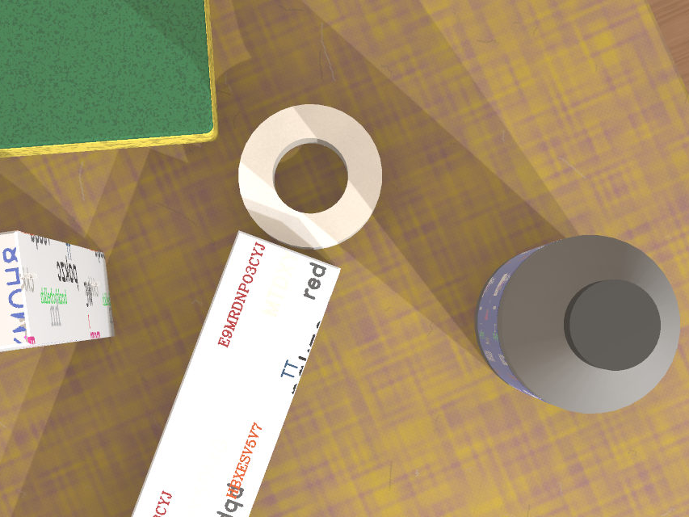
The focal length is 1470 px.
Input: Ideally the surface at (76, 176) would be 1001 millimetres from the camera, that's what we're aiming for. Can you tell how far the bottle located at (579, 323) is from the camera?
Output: 483 millimetres
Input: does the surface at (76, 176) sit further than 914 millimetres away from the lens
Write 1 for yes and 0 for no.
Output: 0
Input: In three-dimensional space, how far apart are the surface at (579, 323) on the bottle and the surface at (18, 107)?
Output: 257 millimetres
